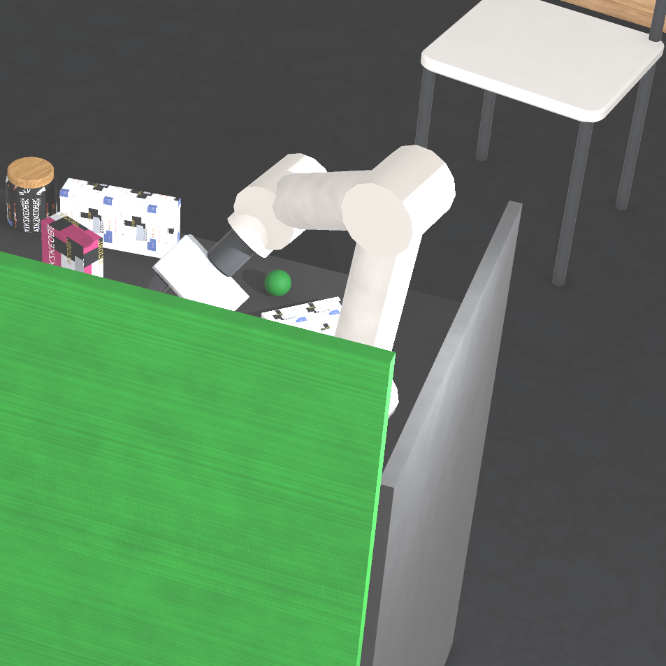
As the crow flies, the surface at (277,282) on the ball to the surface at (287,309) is 7 cm.
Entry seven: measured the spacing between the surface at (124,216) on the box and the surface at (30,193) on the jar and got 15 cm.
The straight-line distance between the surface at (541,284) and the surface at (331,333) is 154 cm.
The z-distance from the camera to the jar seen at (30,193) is 275 cm.
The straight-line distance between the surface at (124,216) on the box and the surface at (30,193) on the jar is 15 cm.
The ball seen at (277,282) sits 268 cm from the camera.
